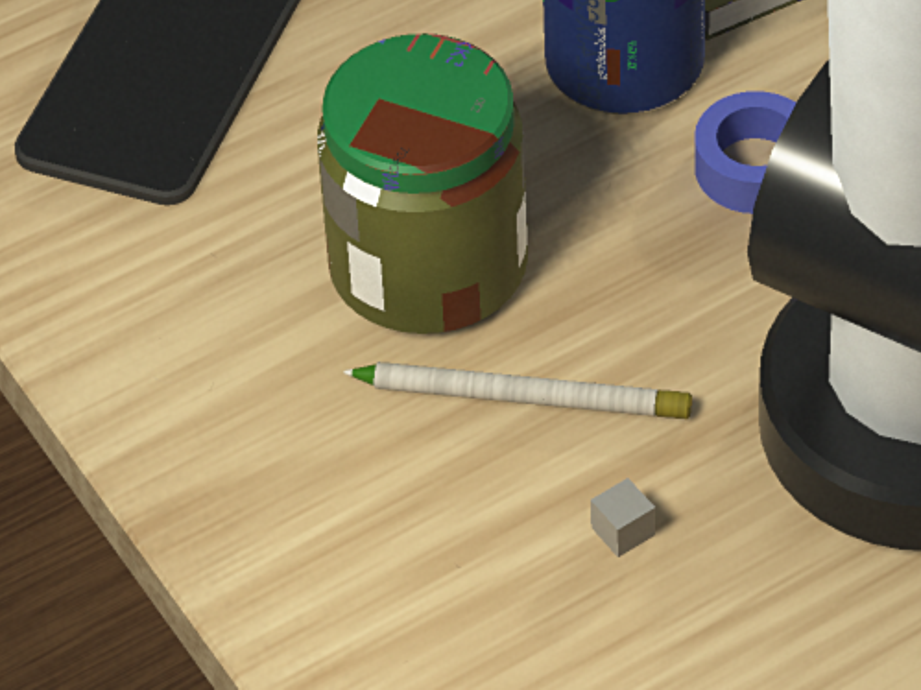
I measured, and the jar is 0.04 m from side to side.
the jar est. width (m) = 0.04
